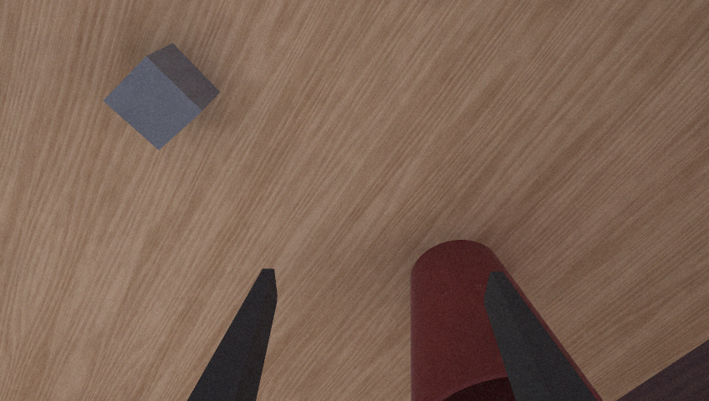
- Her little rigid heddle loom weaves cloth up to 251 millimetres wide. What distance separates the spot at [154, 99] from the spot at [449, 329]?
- ~172 millimetres.
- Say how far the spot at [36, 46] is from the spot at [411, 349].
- ~243 millimetres.
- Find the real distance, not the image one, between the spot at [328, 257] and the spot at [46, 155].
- ~172 millimetres.
